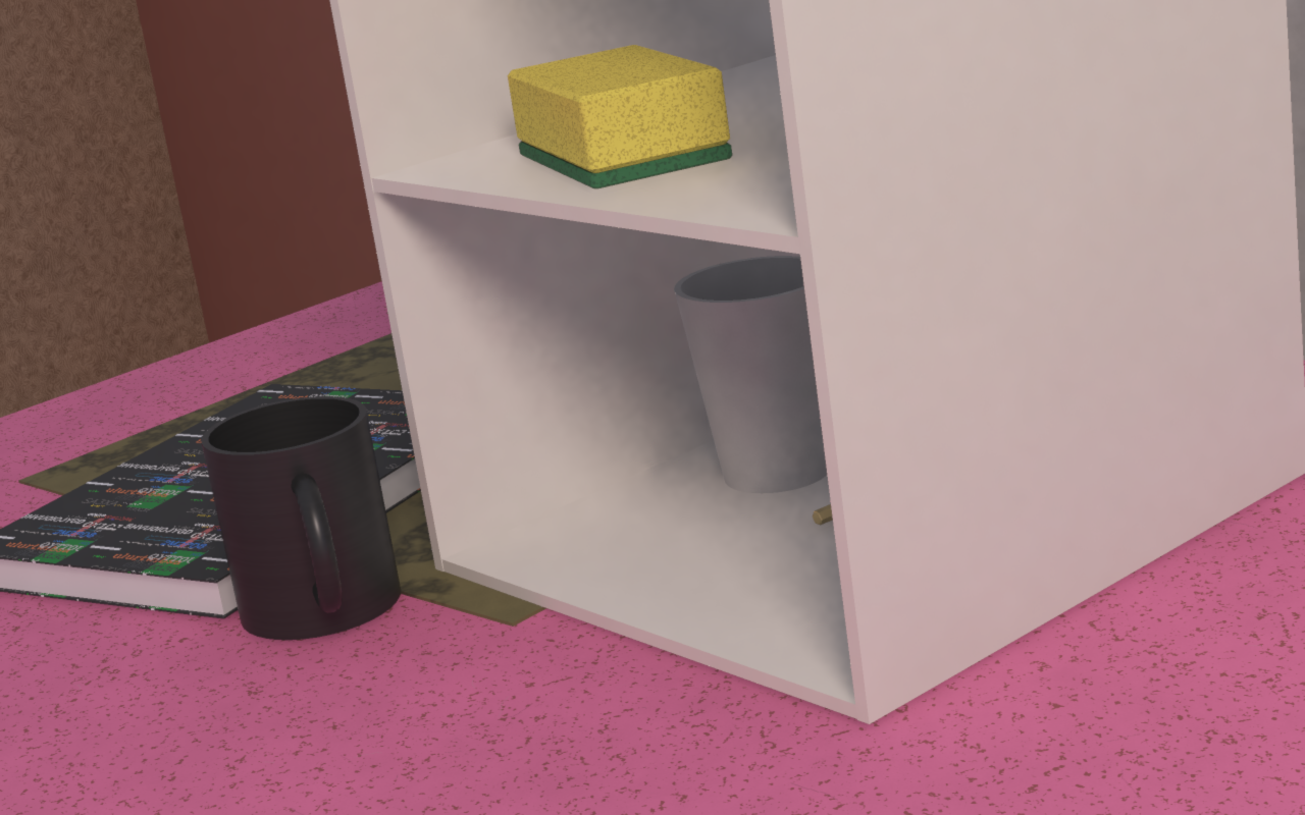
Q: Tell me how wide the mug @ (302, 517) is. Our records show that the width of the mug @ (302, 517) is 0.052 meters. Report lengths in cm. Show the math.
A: Actual size ≈ 5.2 cm (from the question)
There's nothing to calculate: the width is 5.2 cm.
